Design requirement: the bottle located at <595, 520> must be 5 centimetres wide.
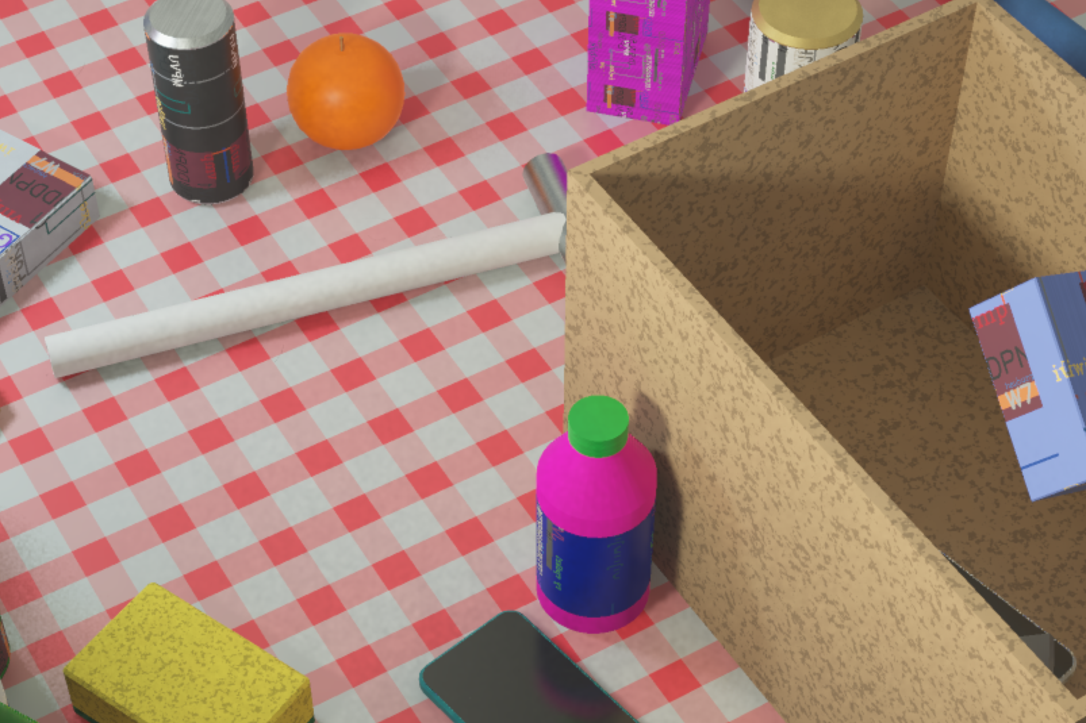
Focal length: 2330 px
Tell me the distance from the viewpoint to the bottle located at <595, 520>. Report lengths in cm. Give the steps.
Actual size ≈ 6.0 cm
Edges: (536, 512), (653, 516)
Size in the image = √((653 − 536)² + (516 − 512)²) = 117 px
Depth = focal length × actual size ÷ size in the image = 2330 × 6.0 ÷ 117 = 119.5 cm
